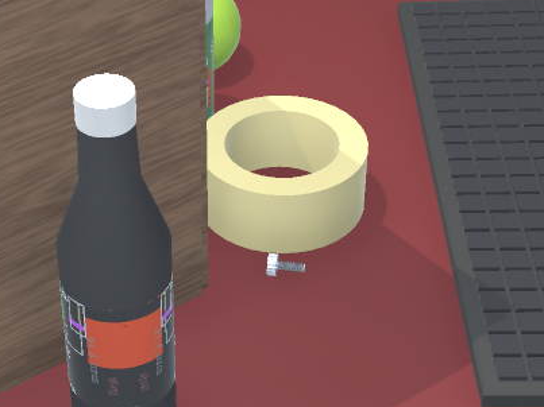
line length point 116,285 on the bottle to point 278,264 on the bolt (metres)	0.22
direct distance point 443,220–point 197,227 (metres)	0.18
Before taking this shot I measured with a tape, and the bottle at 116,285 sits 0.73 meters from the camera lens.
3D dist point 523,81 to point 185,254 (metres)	0.33
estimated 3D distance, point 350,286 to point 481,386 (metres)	0.12
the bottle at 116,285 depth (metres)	0.73
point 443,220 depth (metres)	0.98
